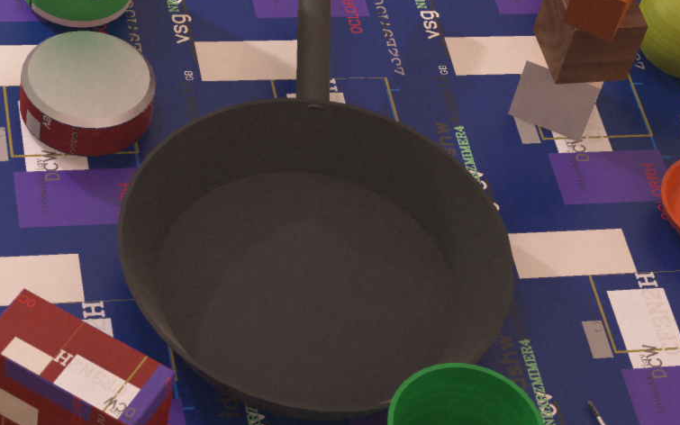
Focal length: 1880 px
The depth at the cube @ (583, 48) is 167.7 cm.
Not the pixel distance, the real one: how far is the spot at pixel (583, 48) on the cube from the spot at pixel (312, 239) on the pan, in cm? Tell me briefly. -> I get 29.7 cm.
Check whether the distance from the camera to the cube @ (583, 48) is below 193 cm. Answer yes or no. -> Yes
